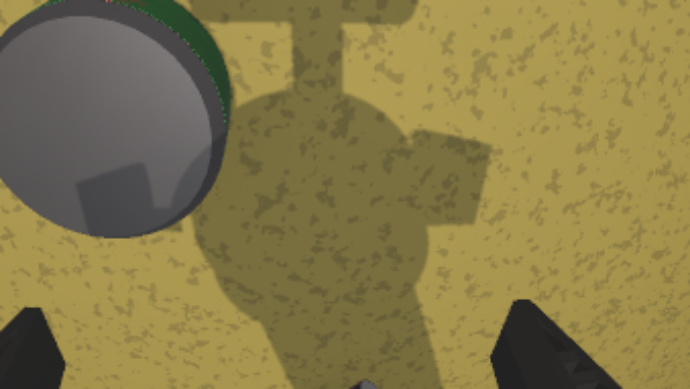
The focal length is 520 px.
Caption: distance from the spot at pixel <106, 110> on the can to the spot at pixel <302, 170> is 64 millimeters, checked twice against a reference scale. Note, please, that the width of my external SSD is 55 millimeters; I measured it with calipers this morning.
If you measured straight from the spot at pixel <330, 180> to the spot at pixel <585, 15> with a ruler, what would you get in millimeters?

94

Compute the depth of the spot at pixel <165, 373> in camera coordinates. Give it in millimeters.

204

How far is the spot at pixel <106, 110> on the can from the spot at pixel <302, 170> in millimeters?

64

